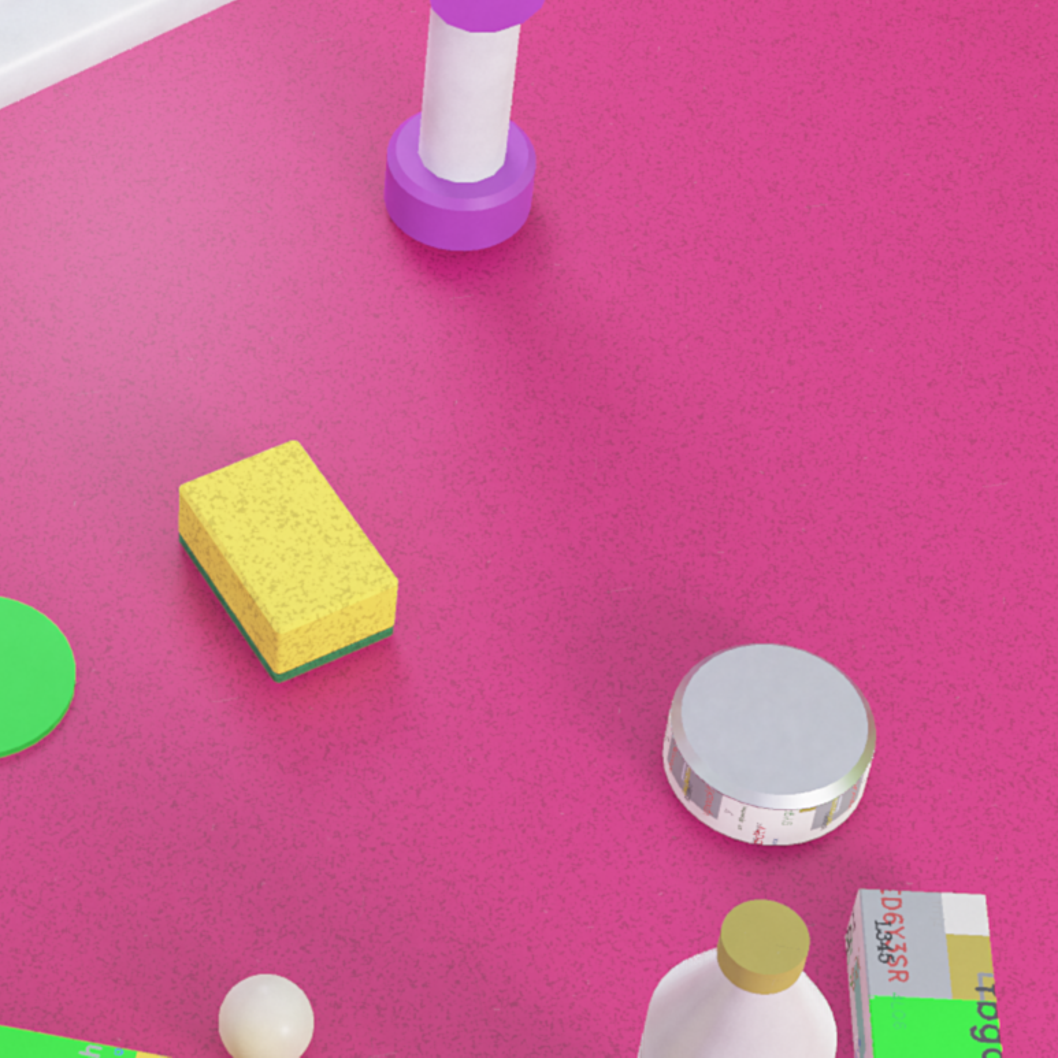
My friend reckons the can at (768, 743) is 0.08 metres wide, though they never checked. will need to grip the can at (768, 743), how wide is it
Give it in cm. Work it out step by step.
Depth ≈ 145.6 cm
Opposite edges: (669, 716), (867, 772)
Size in the image = √((867 - 669)² + (772 - 716)²) = 206 px
Focal length ≈ 3530 px
Actual size = depth × size in the image / focal length = 145.6 × 206 / 3530 = 8.5 cm
